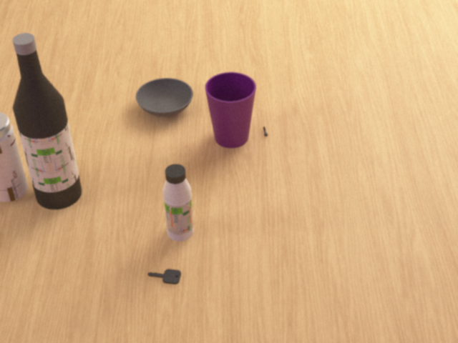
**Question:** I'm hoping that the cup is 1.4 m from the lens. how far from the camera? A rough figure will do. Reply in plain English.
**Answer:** Close to 1.31 m.

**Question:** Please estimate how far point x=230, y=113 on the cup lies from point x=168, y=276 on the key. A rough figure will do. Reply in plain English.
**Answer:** I get 0.31 m.

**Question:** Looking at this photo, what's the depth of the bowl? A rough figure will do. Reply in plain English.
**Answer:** The camera is 1.48 m from the bowl.

